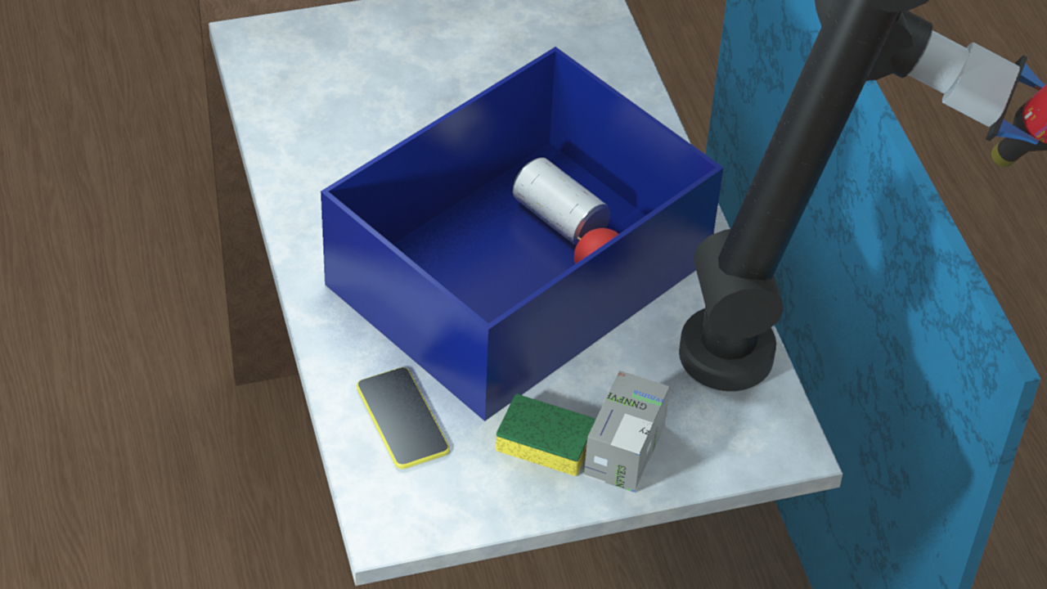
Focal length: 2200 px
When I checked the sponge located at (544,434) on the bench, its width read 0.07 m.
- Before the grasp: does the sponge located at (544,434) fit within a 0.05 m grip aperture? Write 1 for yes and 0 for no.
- 0
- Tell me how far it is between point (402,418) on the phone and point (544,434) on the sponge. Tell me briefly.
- I get 0.16 m.
